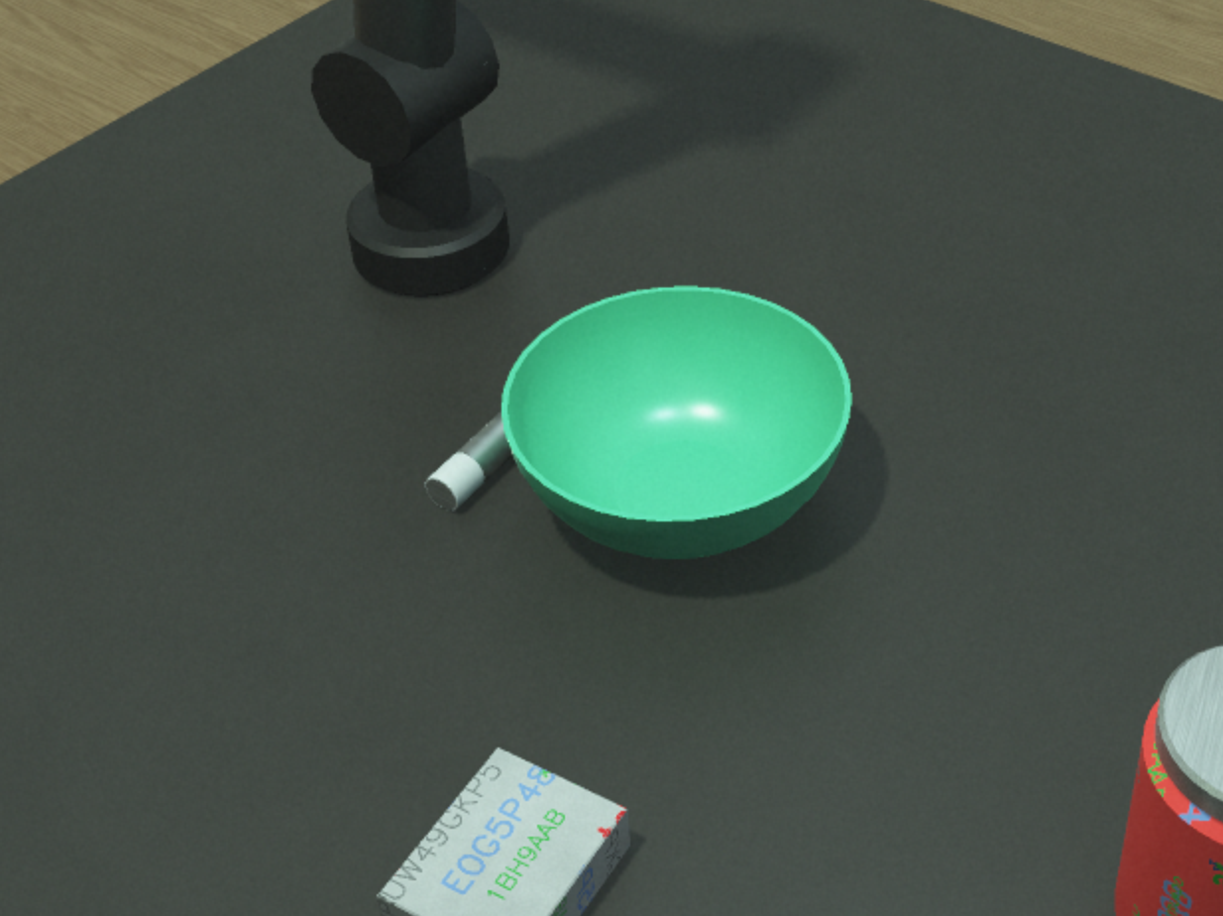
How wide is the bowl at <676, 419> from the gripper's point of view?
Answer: 169 mm
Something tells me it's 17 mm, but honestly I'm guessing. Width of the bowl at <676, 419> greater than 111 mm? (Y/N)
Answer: Y
